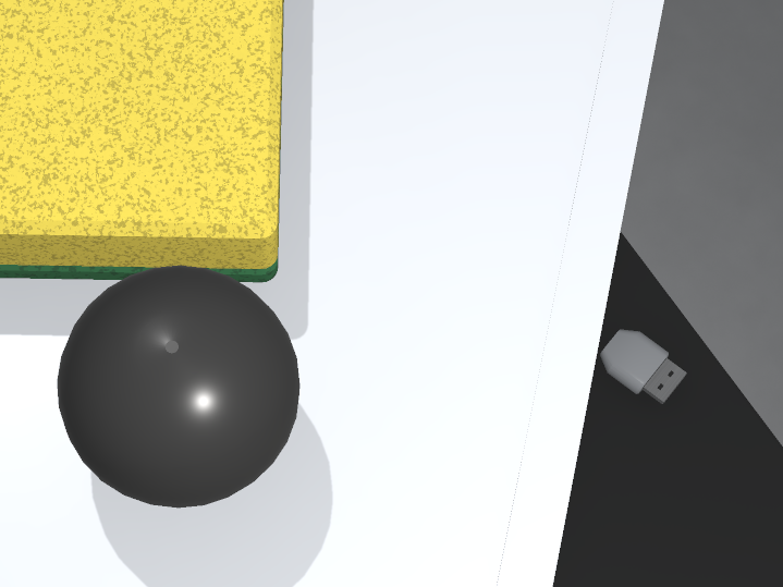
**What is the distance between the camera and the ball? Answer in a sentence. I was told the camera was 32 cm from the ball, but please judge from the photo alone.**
The distance between the lens and the ball is 31.7 cm.

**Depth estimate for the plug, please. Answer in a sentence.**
Along the camera's viewing axis, the plug is 67.5 cm out.

